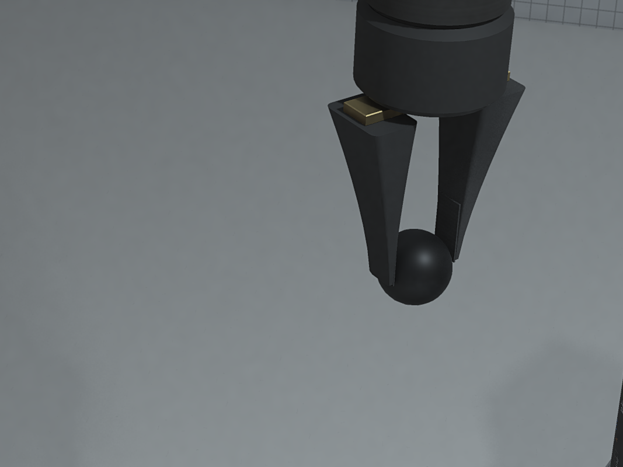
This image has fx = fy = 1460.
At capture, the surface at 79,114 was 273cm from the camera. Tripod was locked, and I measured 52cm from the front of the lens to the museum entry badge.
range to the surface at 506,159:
259cm.
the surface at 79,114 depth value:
273cm.
